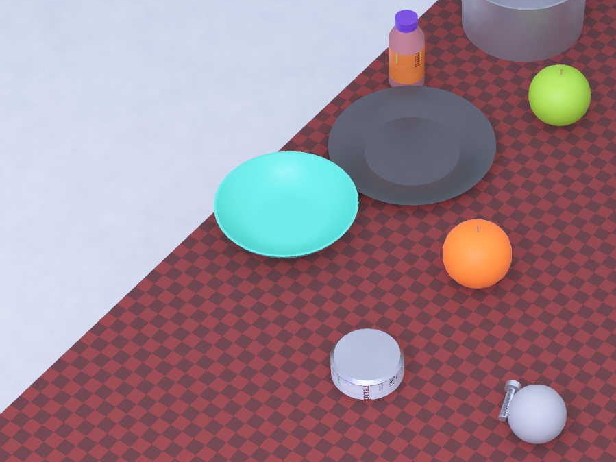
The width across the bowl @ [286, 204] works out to 18cm.
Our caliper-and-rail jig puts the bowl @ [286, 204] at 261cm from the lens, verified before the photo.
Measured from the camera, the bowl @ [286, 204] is 261cm away.
